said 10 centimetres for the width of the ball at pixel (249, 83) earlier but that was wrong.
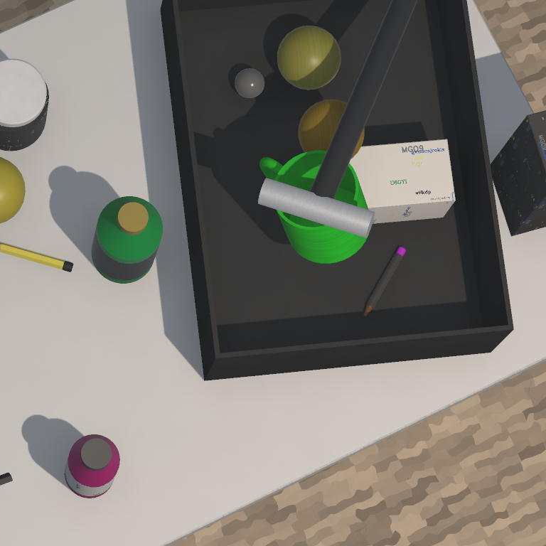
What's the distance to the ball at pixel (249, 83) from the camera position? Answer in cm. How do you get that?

Physical size ≈ 3.0 cm
Endpoints: (234, 83), (264, 83)
Apparent size = 264 - 234 = 30 px
Focal length ≈ 2790 px
Distance = focal length · physical size / apparent size = 2790 · 3.0 / 30 = 279.0 cm
